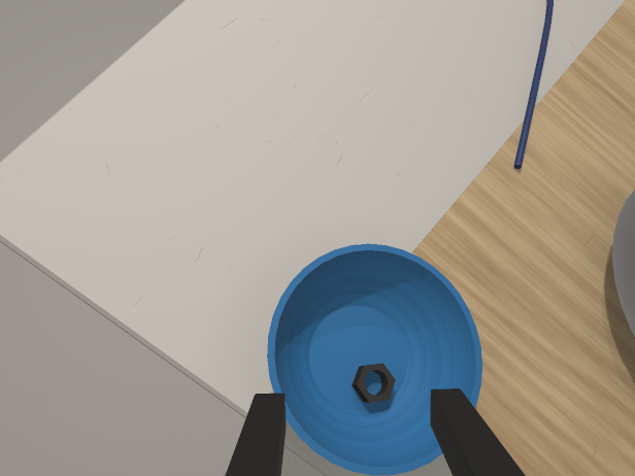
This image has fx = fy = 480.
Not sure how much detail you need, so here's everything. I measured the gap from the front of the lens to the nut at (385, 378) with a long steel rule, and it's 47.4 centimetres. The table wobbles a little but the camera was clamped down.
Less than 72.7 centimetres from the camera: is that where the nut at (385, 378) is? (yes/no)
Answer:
Yes.
